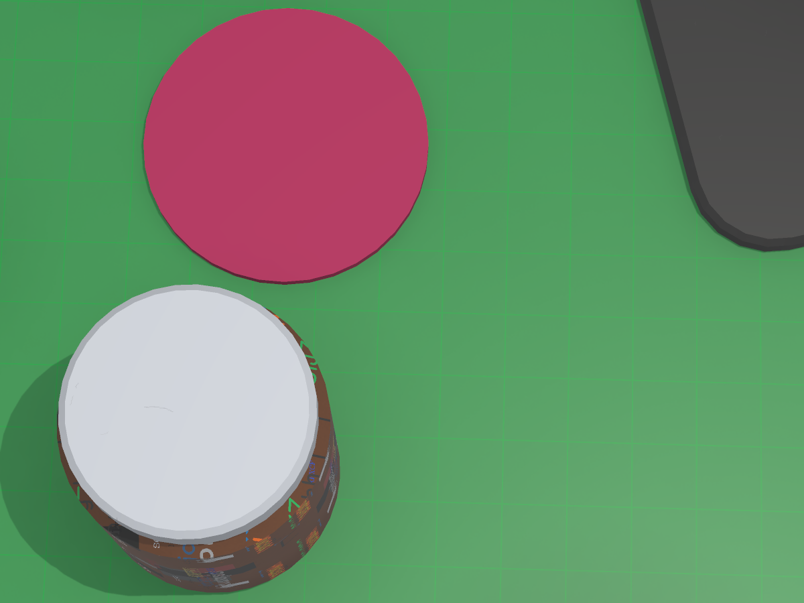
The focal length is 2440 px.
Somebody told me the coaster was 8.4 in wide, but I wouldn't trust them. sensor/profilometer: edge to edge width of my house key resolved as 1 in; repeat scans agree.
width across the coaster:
3.5 in
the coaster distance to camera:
30.5 in
